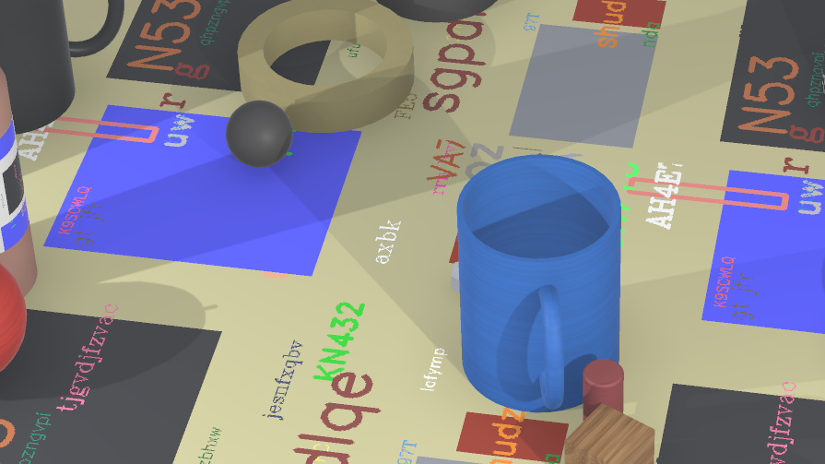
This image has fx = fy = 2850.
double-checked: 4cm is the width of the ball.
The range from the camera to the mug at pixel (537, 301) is 153cm.
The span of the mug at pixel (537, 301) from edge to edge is 9cm.
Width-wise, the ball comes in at 4cm.
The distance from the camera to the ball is 172cm.
